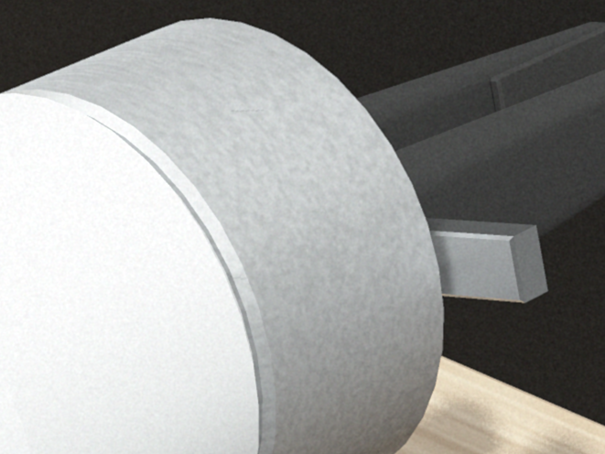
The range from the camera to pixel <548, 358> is 1.449 metres.
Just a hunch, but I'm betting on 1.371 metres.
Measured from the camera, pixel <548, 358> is 1.449 metres away.
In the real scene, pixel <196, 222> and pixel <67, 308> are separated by 0.028 metres, point to point.
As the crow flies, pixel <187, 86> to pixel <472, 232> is 0.045 metres.
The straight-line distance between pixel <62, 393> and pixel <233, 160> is 0.05 metres.
